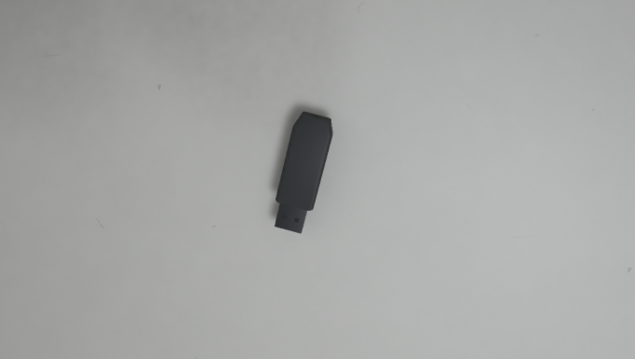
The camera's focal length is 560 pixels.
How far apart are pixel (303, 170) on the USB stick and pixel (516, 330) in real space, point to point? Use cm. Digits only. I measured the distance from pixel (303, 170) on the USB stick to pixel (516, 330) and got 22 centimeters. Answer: 22
